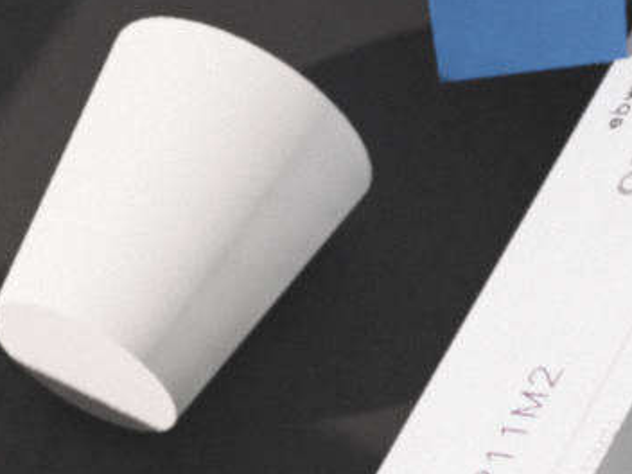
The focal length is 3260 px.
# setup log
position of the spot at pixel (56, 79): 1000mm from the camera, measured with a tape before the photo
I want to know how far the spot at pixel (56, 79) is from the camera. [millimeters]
1000

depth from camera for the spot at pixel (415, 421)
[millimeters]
881

